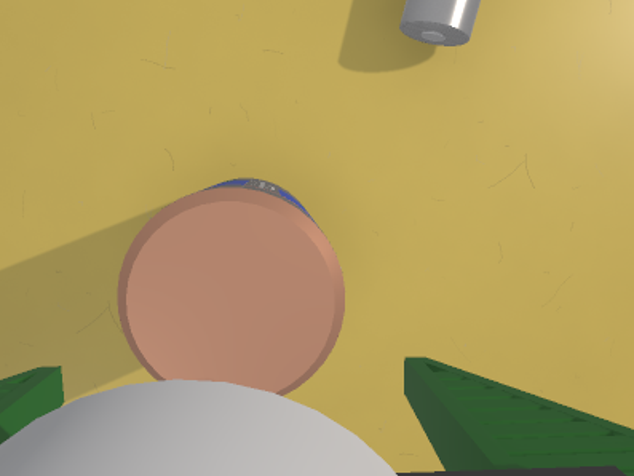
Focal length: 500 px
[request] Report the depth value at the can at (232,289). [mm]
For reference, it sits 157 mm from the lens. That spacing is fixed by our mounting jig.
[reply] The range from the camera to the can at (232,289) is 157 mm.
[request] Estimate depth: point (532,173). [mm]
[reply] The depth at point (532,173) is 275 mm.
